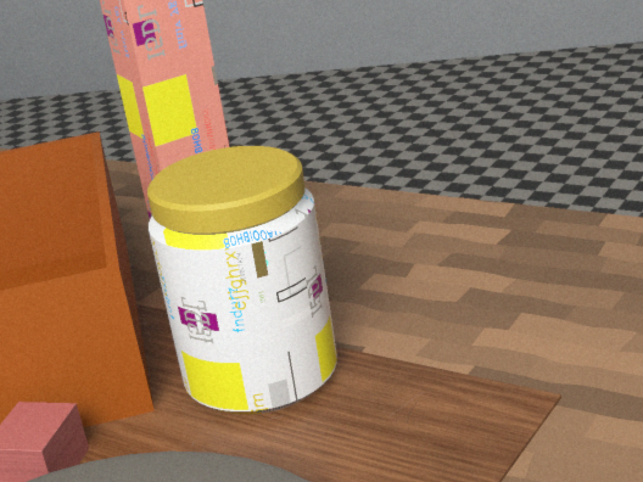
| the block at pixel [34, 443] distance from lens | 20 inches |
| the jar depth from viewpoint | 20.1 inches |
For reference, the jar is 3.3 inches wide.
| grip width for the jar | 3.3 inches |
